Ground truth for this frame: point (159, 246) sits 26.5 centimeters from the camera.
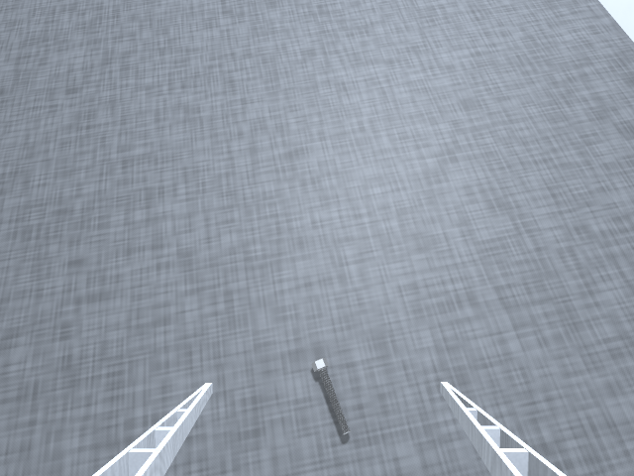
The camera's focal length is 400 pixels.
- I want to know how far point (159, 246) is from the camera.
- 26.5 centimeters
